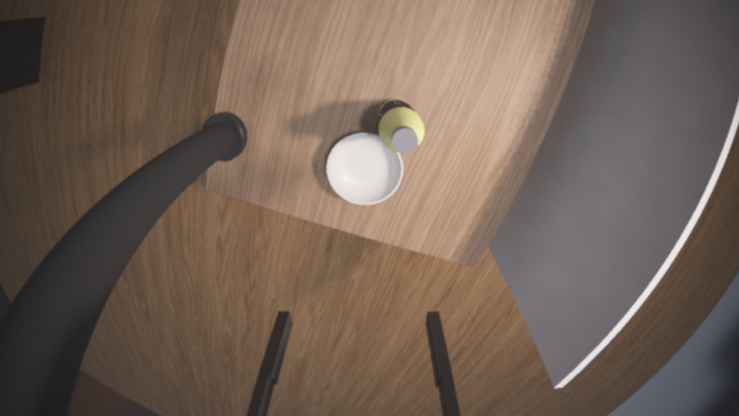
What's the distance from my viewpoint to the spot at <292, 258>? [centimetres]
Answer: Depth: 141.4 cm.
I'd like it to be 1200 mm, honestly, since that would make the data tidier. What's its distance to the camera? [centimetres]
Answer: About 141.4 cm from the camera.
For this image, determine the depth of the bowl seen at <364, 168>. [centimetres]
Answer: The camera is 53.1 cm from the bowl seen at <364, 168>.
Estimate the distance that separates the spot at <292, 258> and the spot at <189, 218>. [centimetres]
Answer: Approximately 56.2 cm.
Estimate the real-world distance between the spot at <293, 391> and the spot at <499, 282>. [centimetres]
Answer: That's roughly 171.2 cm.
